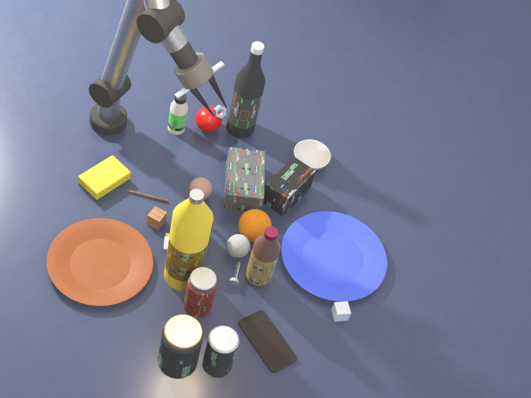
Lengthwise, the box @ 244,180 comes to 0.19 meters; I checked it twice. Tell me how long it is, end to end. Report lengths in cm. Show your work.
Actual size = 19.0 cm (as stated)
No estimate is needed, so the answer is 19.0 cm.
